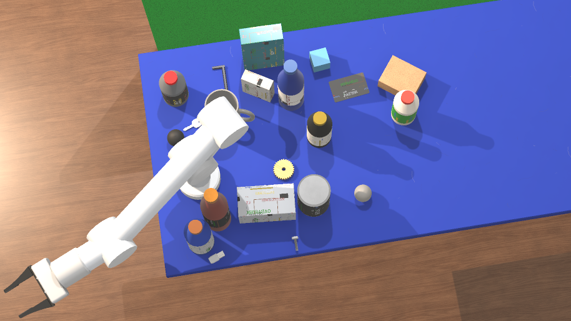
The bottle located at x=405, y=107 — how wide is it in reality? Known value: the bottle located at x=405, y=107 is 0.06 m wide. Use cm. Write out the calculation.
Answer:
True span = 6.0 cm (as stated)
So the width is 6.0 cm.
